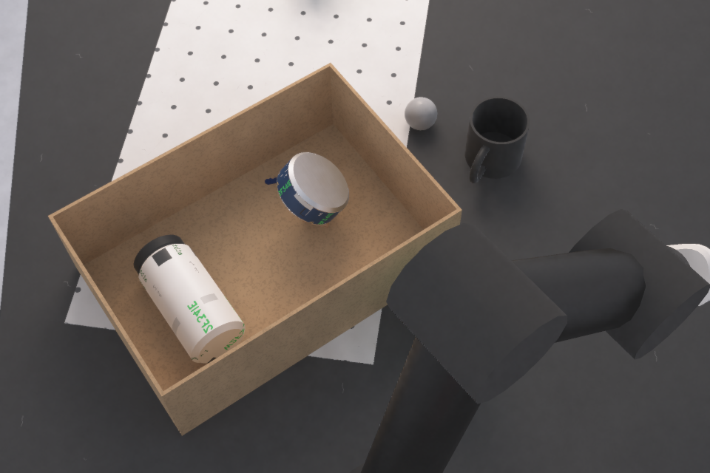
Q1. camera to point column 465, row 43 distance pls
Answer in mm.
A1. 1362

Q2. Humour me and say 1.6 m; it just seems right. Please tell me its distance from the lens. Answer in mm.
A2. 1362

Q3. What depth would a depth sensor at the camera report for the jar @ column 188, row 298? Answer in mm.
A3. 1084

